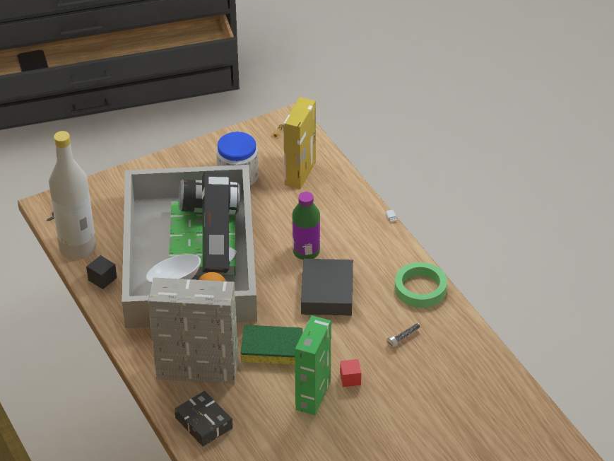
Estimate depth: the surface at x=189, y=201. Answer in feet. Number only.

10.9

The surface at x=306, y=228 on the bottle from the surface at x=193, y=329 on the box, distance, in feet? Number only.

1.3

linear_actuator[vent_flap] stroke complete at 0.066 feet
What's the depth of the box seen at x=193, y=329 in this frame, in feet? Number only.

9.8

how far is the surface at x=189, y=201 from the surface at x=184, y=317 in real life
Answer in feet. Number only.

1.4

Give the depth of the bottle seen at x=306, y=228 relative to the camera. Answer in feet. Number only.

10.7

